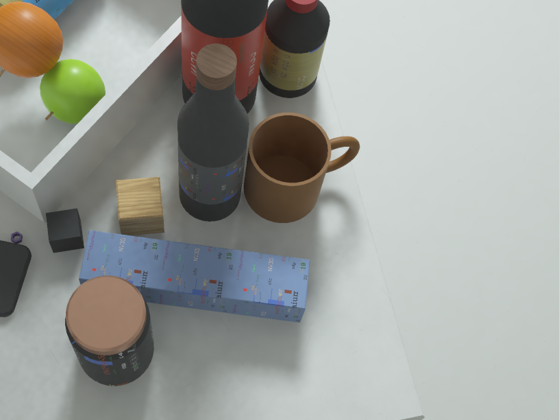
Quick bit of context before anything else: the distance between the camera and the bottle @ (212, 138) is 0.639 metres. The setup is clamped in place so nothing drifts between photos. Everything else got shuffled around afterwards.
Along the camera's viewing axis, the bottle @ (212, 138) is 0.639 metres out.
